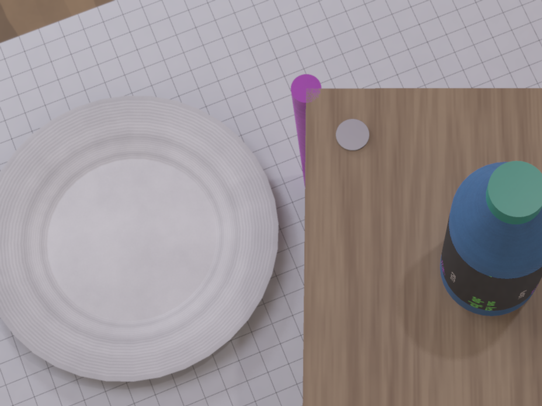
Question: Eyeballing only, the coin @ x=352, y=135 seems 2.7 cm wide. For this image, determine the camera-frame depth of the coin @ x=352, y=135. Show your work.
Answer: True size ≈ 2.1 cm
Edges: (336, 135), (368, 135)
Size in the image = 368 - 336 = 32 px
Focal length ≈ 1330 px
Depth = focal length × true size / size in the image = 1330 × 2.1 / 32 = 87.3 cm
